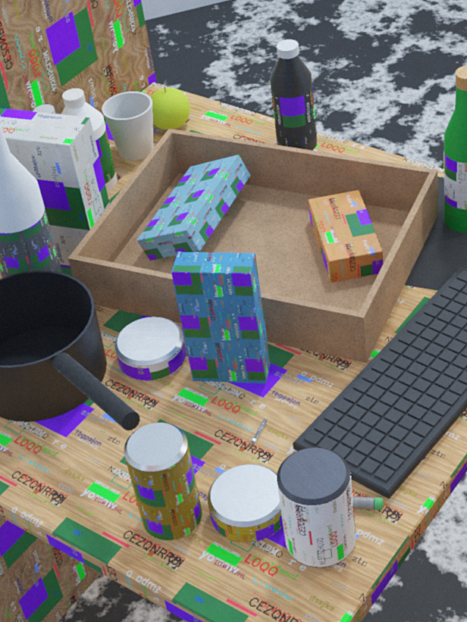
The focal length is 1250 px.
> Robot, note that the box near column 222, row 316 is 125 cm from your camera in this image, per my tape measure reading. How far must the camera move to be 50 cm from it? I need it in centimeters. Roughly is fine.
75 cm
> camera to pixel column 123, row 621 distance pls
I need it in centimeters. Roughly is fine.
roughly 203 cm
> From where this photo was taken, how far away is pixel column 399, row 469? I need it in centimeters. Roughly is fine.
roughly 119 cm
